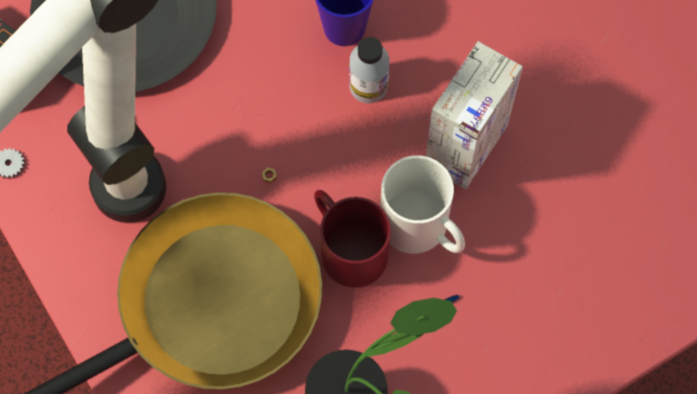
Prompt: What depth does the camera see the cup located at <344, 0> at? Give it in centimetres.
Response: Seen from the camera, the cup located at <344, 0> lies at a depth of 190 centimetres.

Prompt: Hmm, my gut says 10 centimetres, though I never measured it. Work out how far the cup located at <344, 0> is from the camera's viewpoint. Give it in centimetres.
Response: The range from the camera to the cup located at <344, 0> is 190 centimetres.

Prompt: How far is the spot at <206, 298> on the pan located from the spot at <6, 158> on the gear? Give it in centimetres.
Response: A straight line from the spot at <206, 298> on the pan to the spot at <6, 158> on the gear would be 31 centimetres long.

